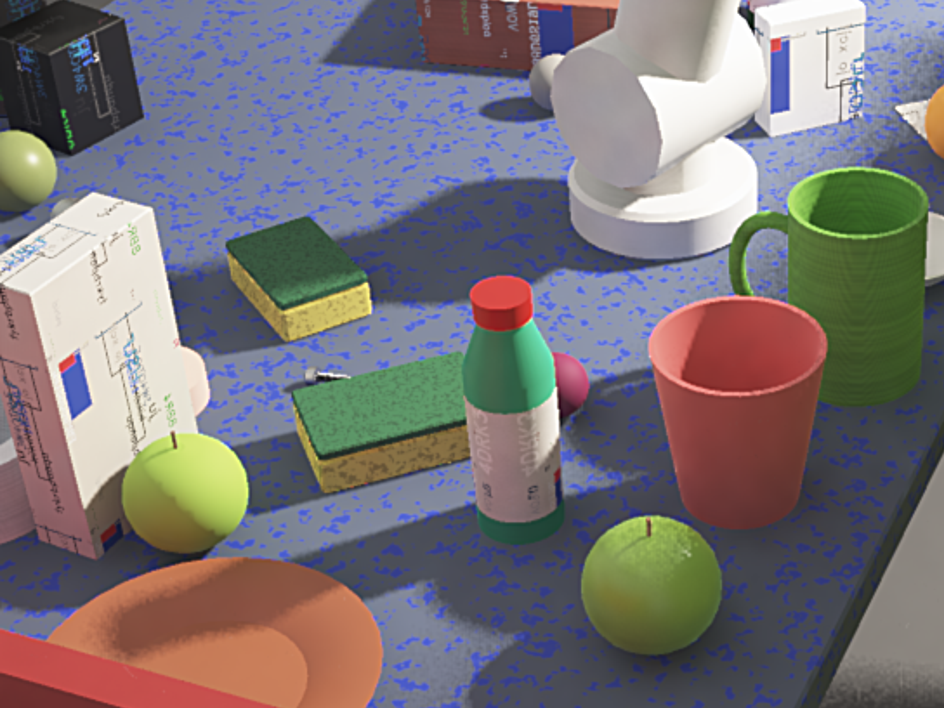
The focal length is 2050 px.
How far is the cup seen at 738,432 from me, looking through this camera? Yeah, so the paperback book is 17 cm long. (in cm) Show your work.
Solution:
Physical size ≈ 12.3 cm
Opposite edges: (738, 297), (738, 528)
Size in pixels = 528 - 297 = 231 px
Depth = focal length * physical size / size in pixels = 2050 * 12.3 / 231 = 109.2 cm
